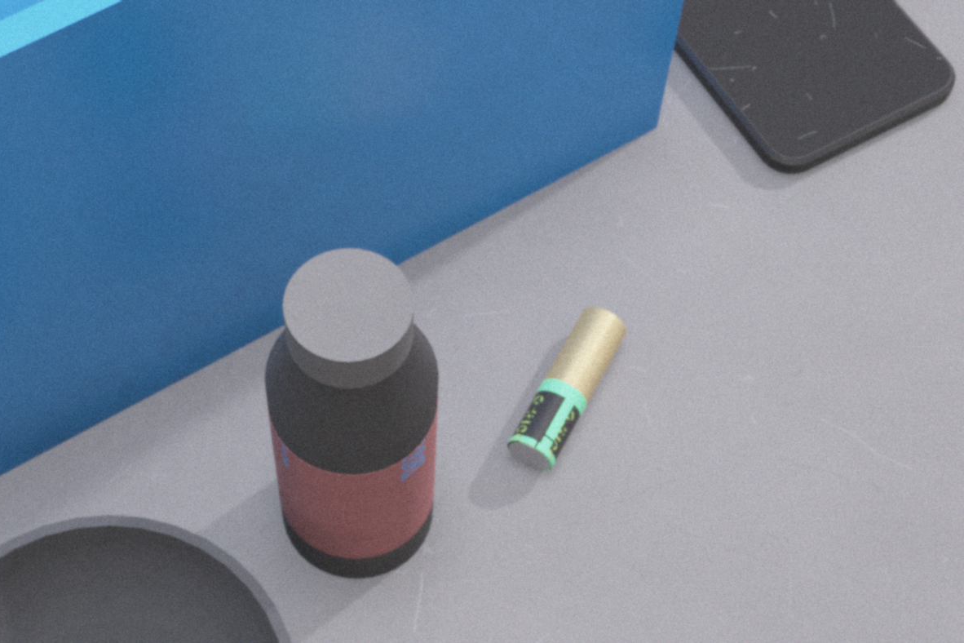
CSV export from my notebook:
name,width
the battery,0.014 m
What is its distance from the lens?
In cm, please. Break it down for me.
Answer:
Real size = 1.4 cm (as stated)
Endpoints: (545, 376), (588, 400)
Size in the image = √((588 - 545)² + (400 - 376)²) = 49 px
Focal length ≈ 1850 px
Depth = focal length · real size / size in the image = 1850 · 1.4 / 49 = 52.9 cm
